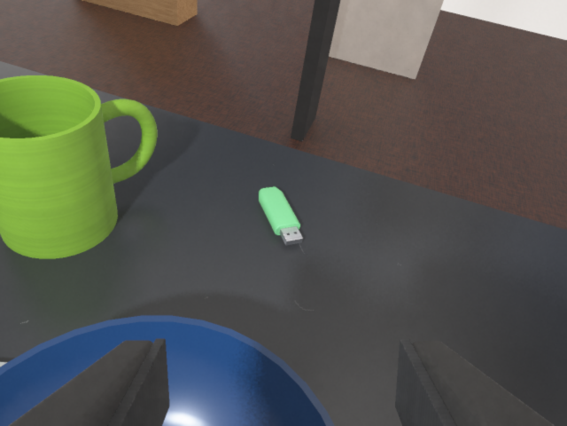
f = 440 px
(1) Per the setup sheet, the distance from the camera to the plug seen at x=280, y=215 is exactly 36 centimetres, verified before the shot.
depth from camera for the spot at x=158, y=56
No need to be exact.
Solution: 298 centimetres
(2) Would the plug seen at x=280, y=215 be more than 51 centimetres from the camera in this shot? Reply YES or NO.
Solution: NO
